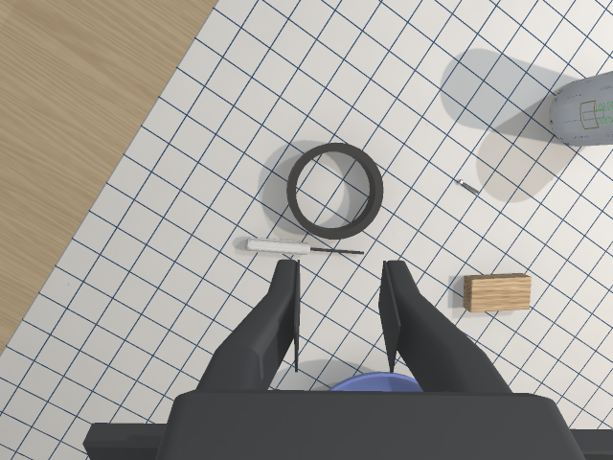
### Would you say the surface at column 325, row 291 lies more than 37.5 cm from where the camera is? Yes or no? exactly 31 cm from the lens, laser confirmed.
no

